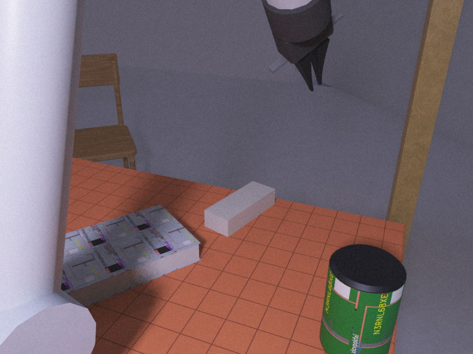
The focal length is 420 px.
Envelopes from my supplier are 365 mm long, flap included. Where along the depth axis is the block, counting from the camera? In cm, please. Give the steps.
Real span ≈ 5.8 cm
Endpoints: (231, 193), (248, 222)
Apparent span = √((248 − 231)² + (222 − 193)²) = 34 px
Distance = focal length × real span / apparent span = 420 × 5.8 / 34 = 71.6 cm
